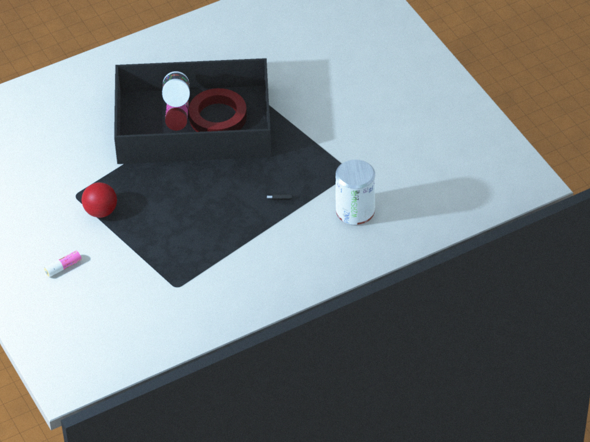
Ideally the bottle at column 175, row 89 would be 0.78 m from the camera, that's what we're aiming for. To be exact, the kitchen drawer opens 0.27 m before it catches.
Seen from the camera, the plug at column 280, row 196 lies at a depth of 4.08 m.
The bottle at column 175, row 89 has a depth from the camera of 4.09 m.
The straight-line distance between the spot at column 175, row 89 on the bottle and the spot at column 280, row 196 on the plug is 0.29 m.
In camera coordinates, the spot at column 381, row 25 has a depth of 4.41 m.
